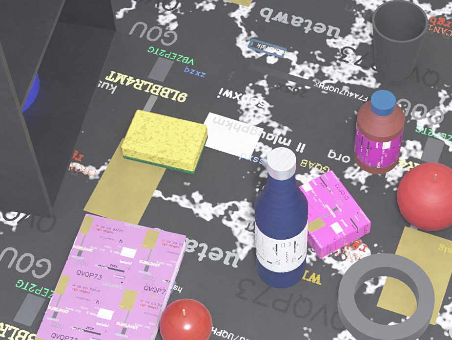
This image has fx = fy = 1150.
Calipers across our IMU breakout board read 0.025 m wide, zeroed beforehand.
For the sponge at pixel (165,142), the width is 0.07 m.
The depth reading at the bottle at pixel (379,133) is 1.4 m.
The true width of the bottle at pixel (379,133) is 0.06 m.
